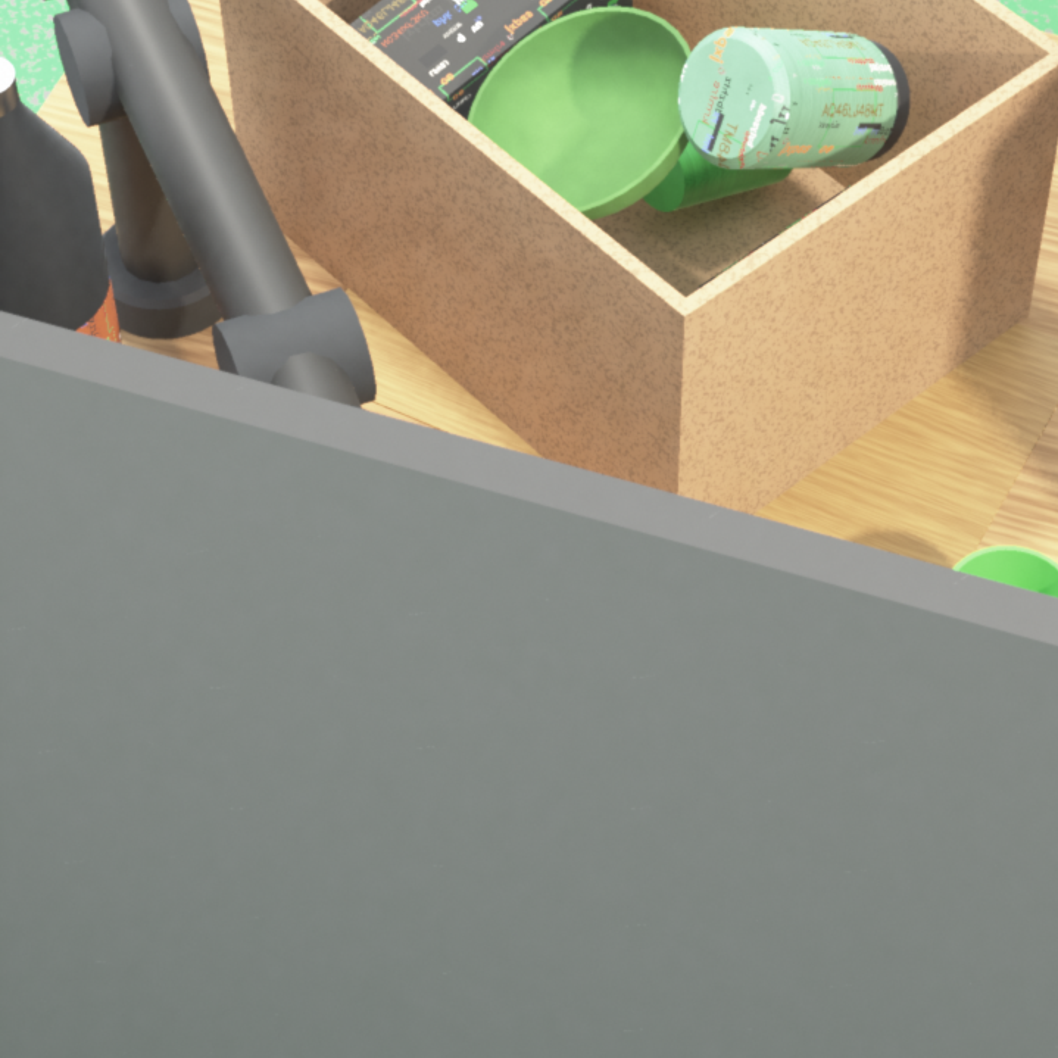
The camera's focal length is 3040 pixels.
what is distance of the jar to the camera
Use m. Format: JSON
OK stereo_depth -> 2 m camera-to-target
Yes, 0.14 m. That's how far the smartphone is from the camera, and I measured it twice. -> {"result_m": 2}
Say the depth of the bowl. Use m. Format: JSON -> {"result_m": 2.16}
